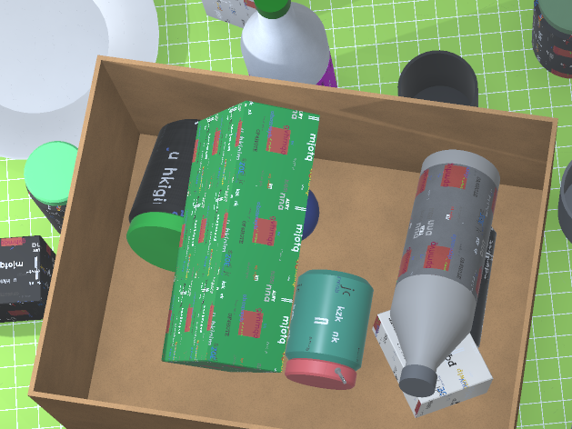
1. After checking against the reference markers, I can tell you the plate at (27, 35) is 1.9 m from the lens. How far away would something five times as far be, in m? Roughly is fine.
9.5 m
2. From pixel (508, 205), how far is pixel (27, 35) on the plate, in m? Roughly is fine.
0.5 m
